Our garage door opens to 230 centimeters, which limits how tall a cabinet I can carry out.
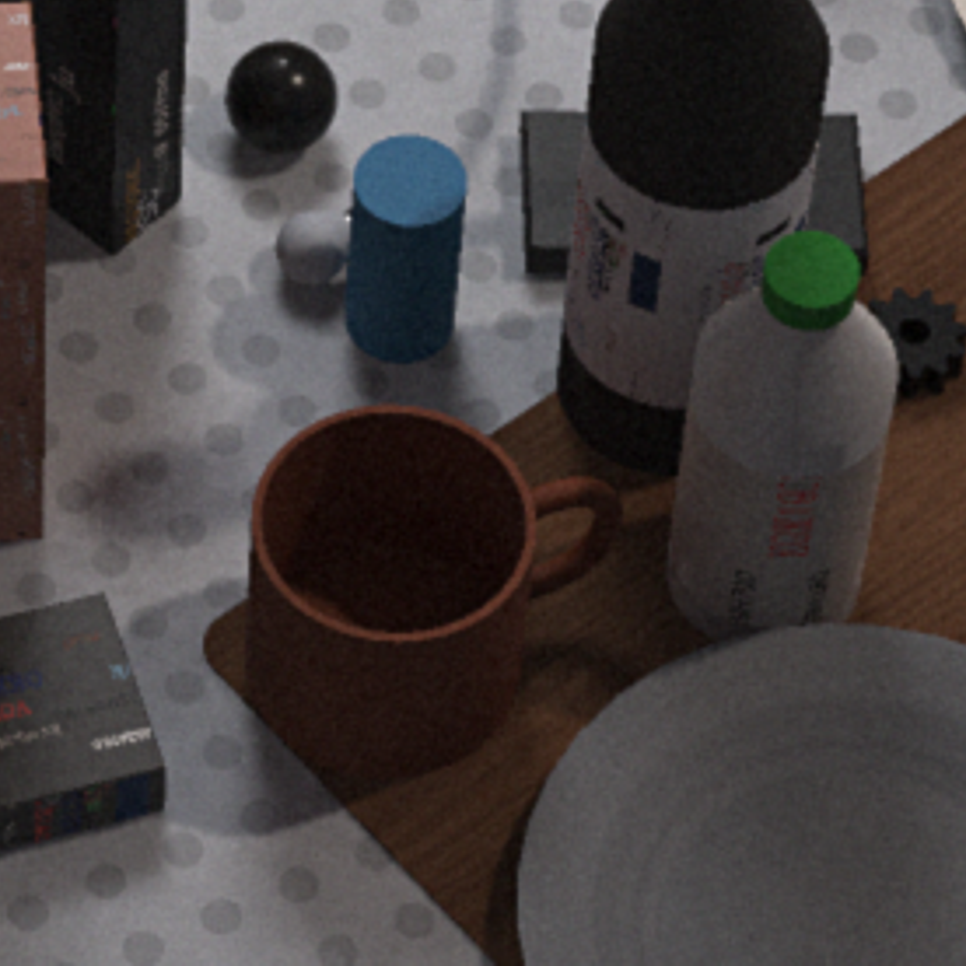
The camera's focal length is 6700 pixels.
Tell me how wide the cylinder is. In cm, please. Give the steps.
Distance from the camera ≈ 225.6 cm
Endpoints: (351, 244), (459, 254)
Size in pixels = √((459 - 351)² + (254 - 244)²) = 108 px
Real size = distance from the camera × size in pixels / focal length = 225.6 × 108 / 6700 = 3.6 cm
